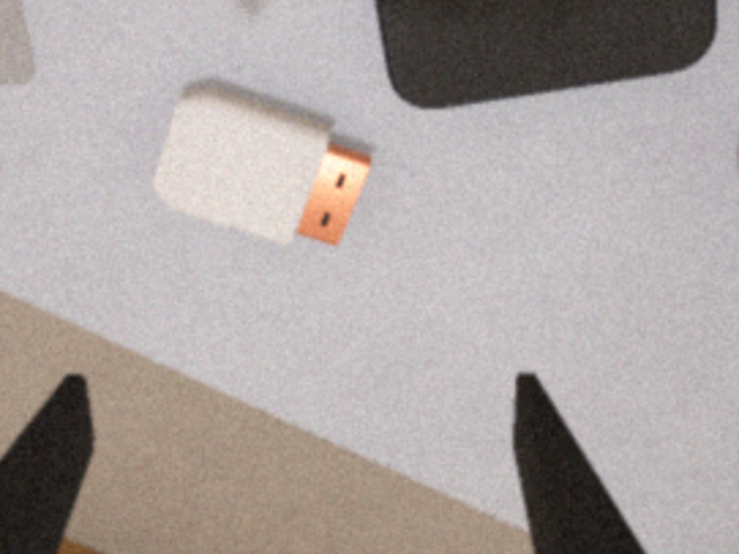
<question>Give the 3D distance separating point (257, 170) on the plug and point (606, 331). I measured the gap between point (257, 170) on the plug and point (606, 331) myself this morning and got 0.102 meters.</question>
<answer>0.102 meters</answer>
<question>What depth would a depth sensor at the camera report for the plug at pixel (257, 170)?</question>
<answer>0.251 meters</answer>
